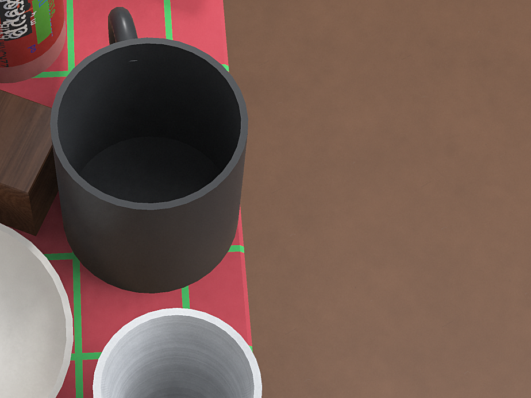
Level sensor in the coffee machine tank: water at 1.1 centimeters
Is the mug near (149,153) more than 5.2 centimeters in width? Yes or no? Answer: Yes
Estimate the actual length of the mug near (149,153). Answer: The overall length of the mug near (149,153) works out to 11.7 centimeters.
